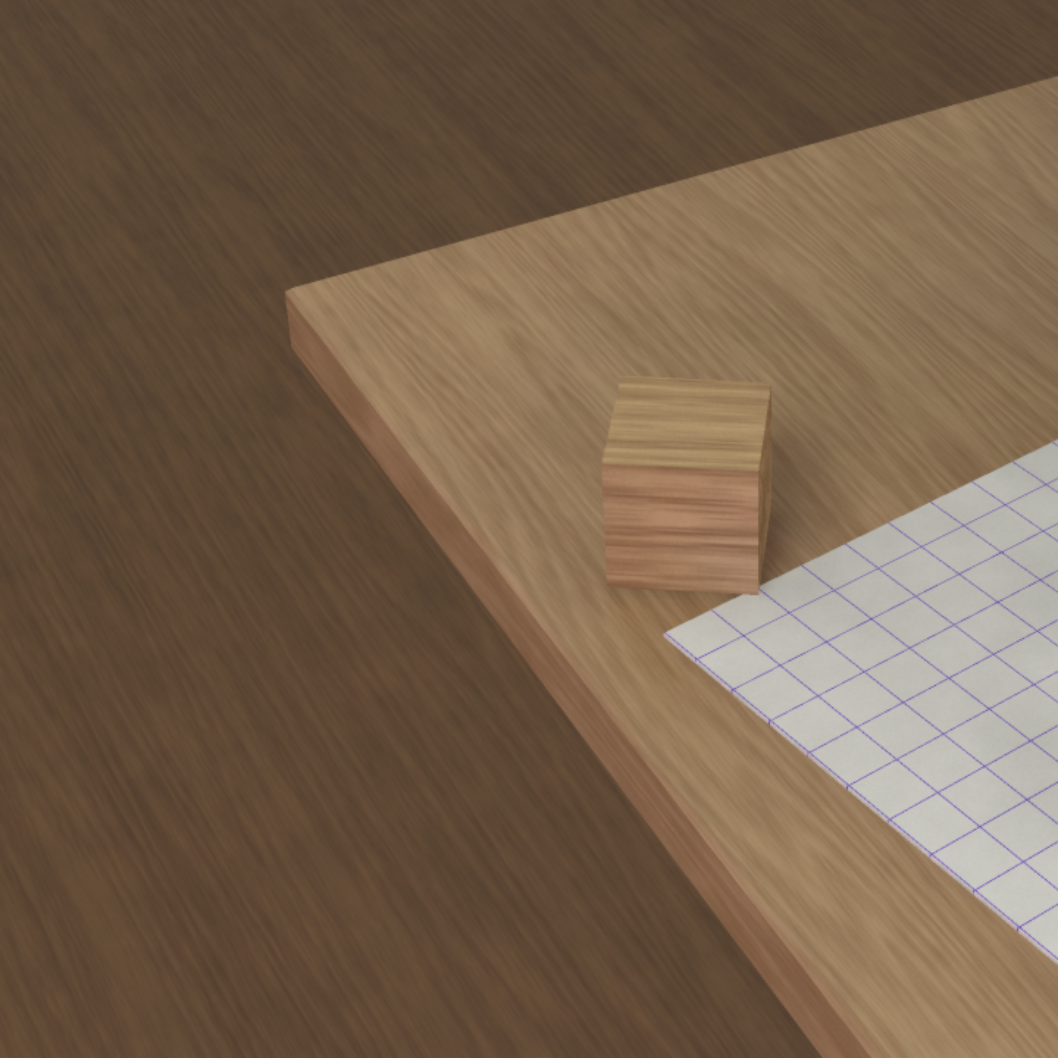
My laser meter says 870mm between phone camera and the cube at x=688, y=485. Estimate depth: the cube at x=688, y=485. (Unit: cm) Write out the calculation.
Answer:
Distance from the camera = 87.0 cm (your figure)
There's nothing to calculate: the depth is 87.0 cm.
